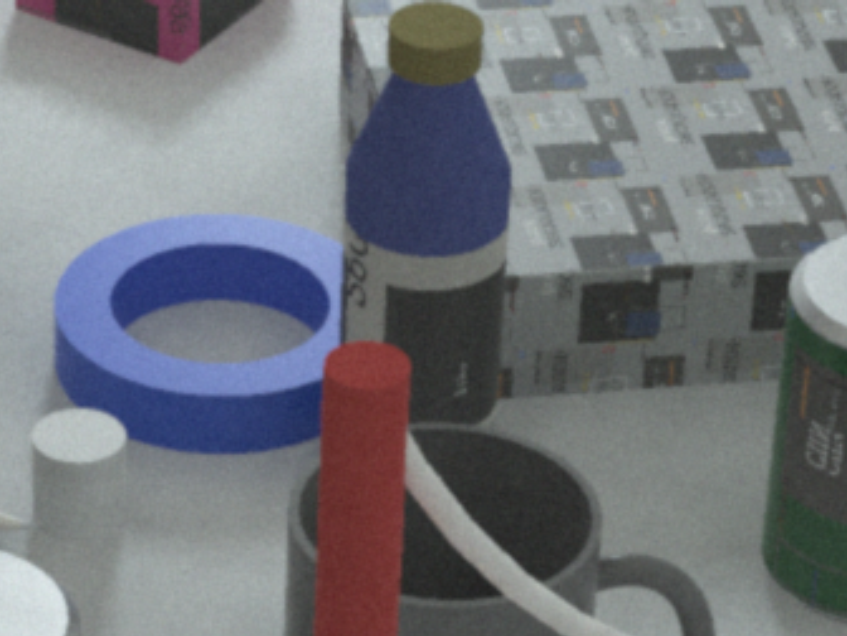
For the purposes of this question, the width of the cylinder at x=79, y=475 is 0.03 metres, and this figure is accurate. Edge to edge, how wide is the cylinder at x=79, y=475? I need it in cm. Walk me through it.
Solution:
True span = 3.0 cm, as given
So the width is 3.0 cm.
